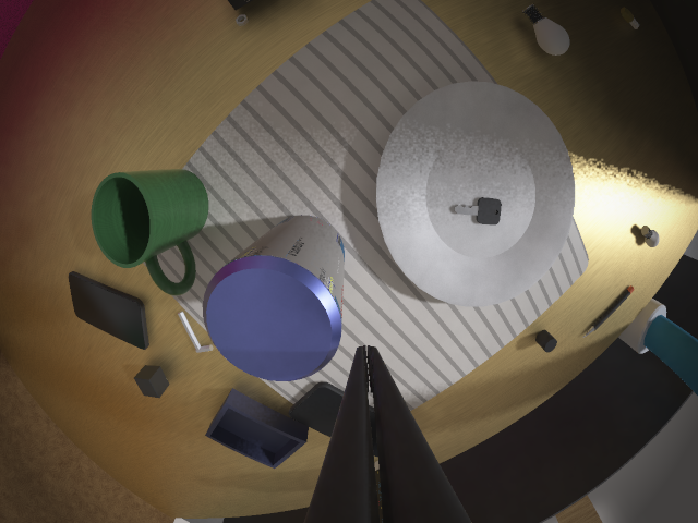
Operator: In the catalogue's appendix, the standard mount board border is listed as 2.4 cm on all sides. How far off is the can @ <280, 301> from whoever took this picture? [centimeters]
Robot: Somewhere near 11.2 cm.
